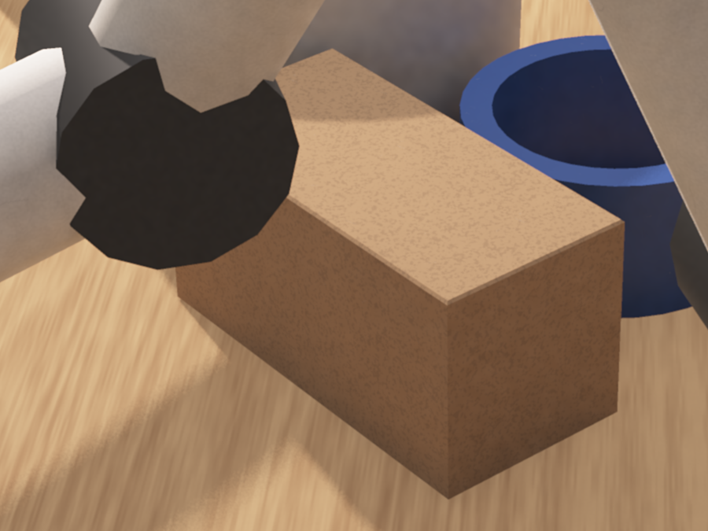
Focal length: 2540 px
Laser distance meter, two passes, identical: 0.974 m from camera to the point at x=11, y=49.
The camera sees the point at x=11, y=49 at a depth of 0.974 m.
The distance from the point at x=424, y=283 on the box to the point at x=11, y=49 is 0.321 m.
